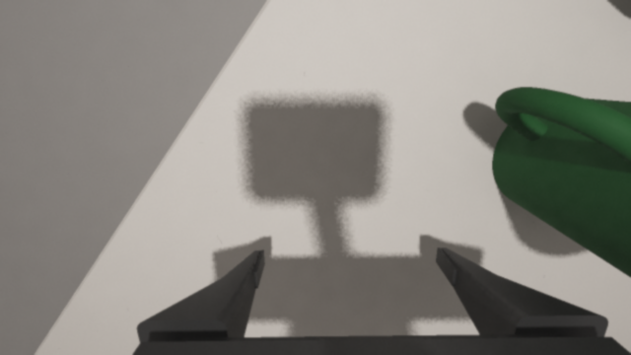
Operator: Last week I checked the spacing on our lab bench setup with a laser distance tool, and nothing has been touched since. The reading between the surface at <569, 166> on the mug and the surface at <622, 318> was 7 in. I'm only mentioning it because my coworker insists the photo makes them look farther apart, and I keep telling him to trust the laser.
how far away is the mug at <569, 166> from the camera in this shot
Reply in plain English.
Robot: The depth is 5 in.
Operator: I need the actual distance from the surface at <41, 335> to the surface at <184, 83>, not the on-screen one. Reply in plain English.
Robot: 42 in
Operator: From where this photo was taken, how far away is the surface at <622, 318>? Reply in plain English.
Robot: 8 in.
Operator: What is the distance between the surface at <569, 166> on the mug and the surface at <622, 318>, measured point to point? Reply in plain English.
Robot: It comes to 7 in.
